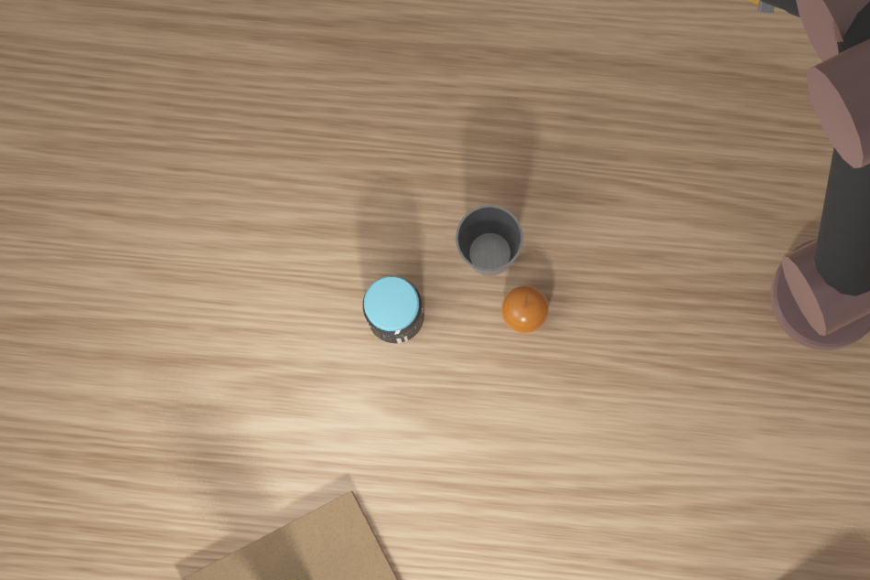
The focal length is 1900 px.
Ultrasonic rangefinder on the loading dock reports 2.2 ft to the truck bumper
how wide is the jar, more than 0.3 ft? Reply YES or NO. NO
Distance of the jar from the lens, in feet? about 7.7 ft
